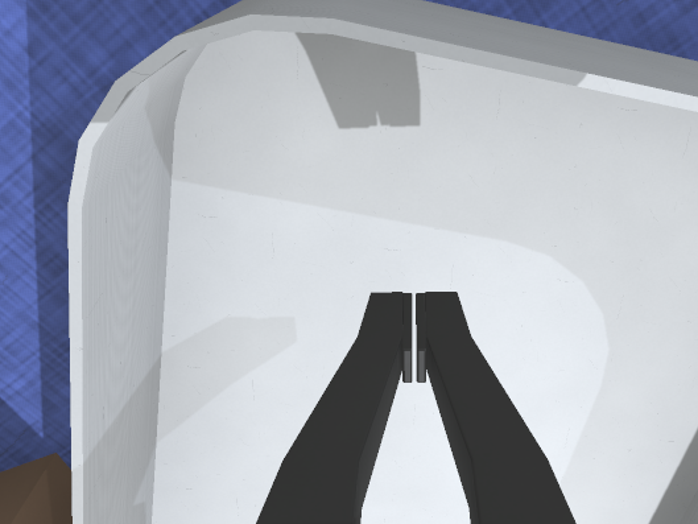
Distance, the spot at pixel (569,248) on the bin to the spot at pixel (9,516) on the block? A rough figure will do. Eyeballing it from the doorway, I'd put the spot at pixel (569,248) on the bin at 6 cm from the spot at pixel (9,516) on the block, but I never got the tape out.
Approximately 21 cm
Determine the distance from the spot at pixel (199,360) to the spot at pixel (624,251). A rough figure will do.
Approximately 15 cm
